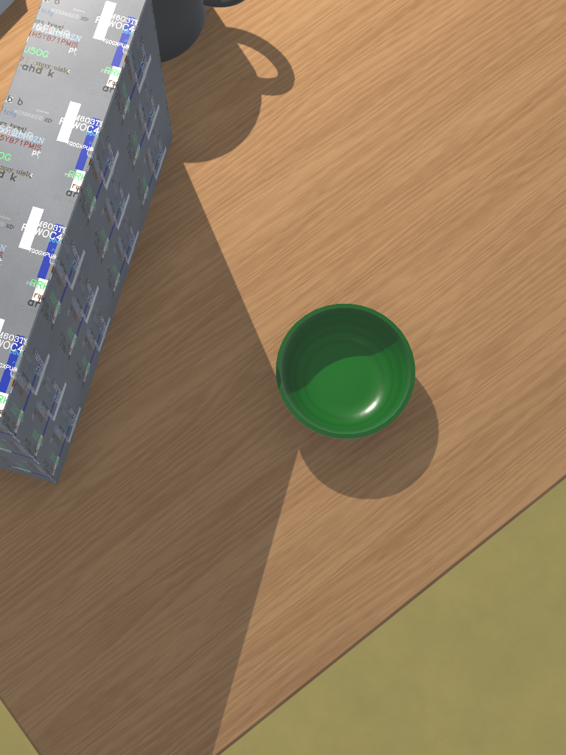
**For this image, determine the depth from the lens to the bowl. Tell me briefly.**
0.875 m, roughly.

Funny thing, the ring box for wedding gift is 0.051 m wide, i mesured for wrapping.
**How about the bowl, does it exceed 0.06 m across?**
yes

